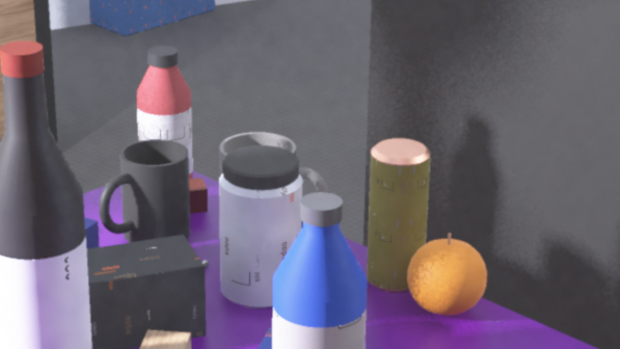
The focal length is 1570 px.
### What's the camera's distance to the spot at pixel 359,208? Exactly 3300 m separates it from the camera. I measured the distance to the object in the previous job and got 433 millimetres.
That 3300 m doesn't fit this picture. I'd estimate 3269 millimetres.

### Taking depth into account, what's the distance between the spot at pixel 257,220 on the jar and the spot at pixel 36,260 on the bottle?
About 254 millimetres apart.

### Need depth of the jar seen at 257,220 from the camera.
1357 millimetres or so.

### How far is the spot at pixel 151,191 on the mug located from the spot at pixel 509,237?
That's roughly 519 millimetres.

